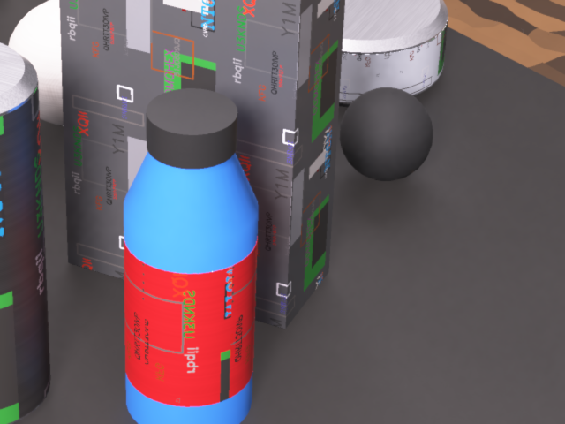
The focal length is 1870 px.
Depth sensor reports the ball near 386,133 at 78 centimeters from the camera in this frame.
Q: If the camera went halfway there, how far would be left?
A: It works out to 39 centimeters.
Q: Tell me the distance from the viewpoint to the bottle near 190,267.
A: Depth: 62 centimeters.
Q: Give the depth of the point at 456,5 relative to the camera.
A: Depth: 251 centimeters.
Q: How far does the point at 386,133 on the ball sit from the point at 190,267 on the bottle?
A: Straight line: 18 centimeters.
